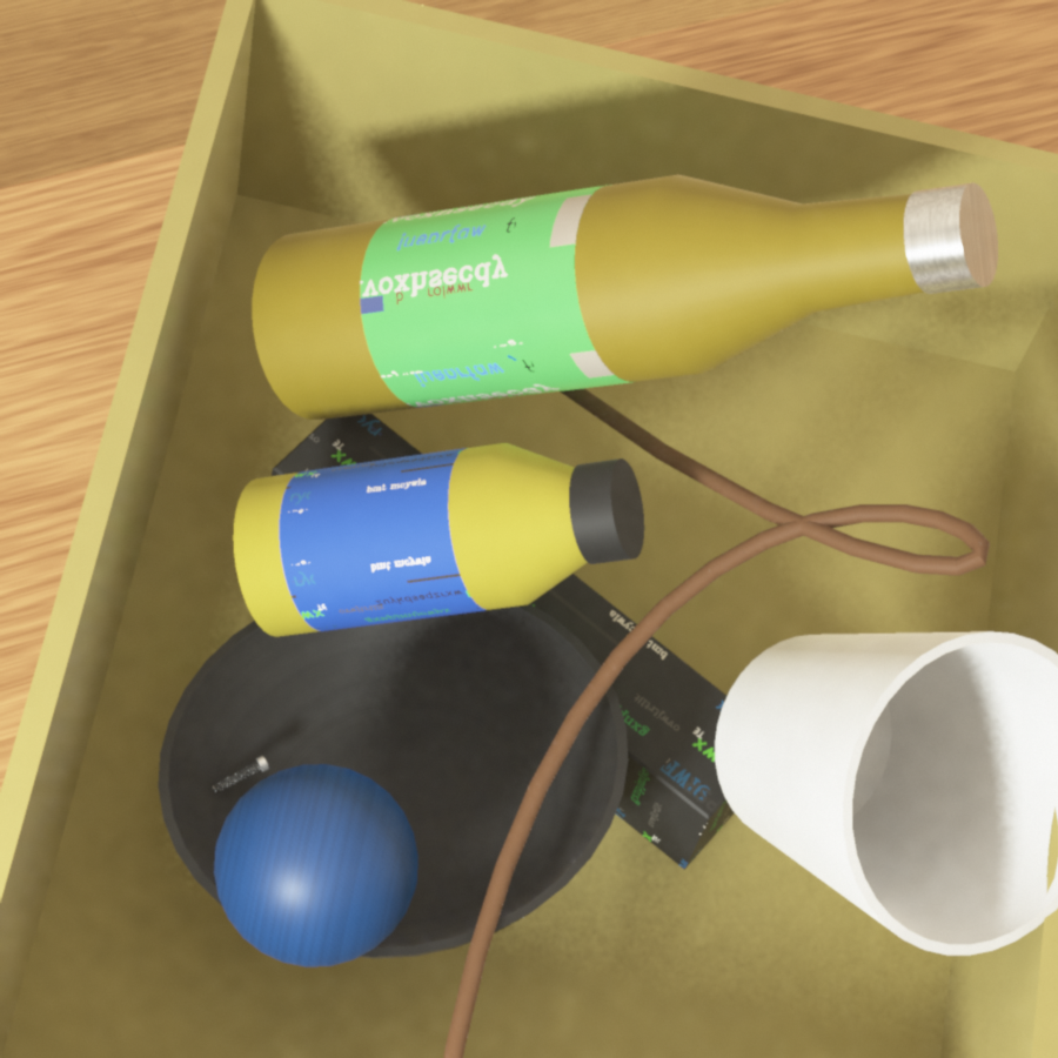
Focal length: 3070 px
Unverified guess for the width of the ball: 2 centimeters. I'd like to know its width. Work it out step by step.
Distance from the camera ≈ 85.0 cm
Edges: (226, 910), (406, 820)
Size in pixels = √((406 − 226)² + (910 − 820)²) = 201 px
Real size = distance from the camera × size in pixels / focal length = 85.0 × 201 / 3070 = 5.6 cm
